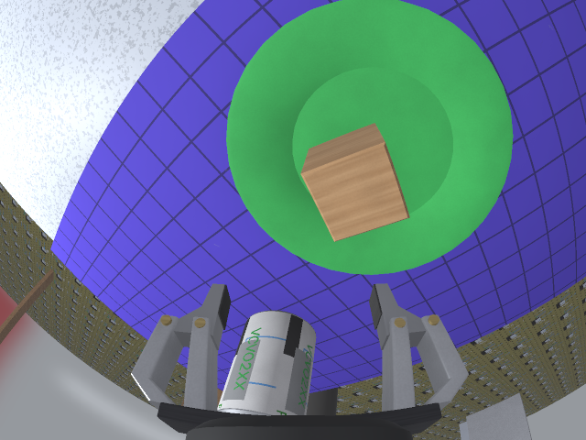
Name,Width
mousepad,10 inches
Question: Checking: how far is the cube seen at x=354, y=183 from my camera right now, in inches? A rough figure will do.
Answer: roughly 5 inches

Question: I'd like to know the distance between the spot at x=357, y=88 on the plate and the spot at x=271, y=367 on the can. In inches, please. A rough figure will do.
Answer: roughly 8 inches

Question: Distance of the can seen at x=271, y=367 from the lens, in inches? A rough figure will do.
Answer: roughly 8 inches

